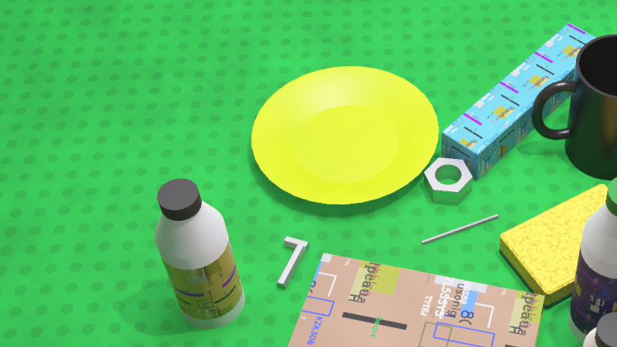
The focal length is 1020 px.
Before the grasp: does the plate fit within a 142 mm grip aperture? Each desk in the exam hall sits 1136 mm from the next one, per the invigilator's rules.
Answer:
No
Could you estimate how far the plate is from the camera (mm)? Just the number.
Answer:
974
